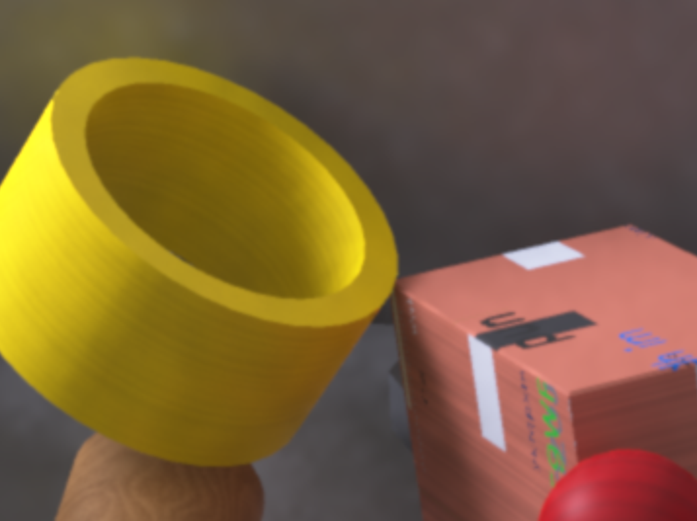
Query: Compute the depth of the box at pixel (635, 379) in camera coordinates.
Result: Roughly 31 in from the viewpoint.
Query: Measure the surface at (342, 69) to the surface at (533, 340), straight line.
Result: I get 5 in.
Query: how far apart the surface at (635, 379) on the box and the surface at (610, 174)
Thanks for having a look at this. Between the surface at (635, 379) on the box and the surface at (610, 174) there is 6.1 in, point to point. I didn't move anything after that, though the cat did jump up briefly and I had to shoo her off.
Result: It comes to 6.1 in.
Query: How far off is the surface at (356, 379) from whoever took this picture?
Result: 39 in.
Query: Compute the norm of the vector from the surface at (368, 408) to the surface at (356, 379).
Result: 0.5 in
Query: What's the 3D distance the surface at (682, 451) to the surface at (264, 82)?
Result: I get 7.6 in.
